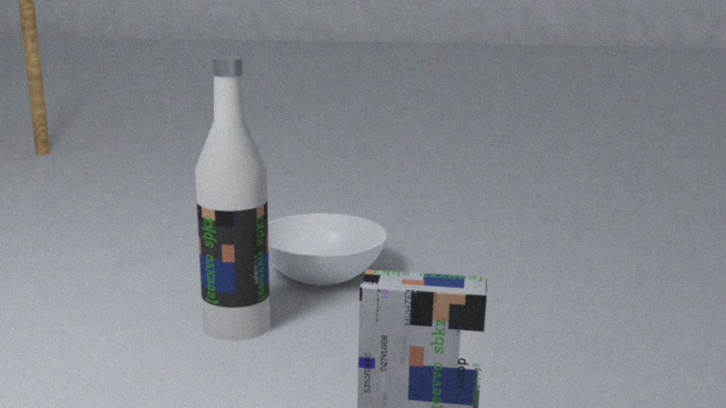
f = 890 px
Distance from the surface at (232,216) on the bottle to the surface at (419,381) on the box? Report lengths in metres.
0.325 meters.
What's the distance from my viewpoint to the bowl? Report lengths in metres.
1.212 meters.
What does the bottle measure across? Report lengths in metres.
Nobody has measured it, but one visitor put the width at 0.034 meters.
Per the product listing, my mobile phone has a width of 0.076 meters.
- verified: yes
0.073 meters.
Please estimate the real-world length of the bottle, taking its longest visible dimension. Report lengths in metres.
0.305 meters.
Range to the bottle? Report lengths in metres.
0.929 meters.
